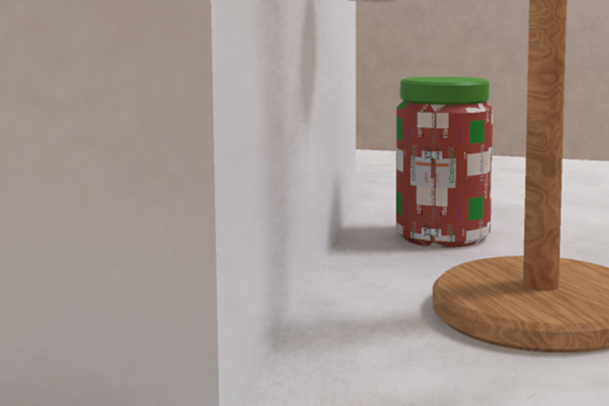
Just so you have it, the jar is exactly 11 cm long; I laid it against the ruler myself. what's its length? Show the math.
Actual size = 11.0 cm (your figure)
No estimate is needed, so the answer is 11.0 cm.
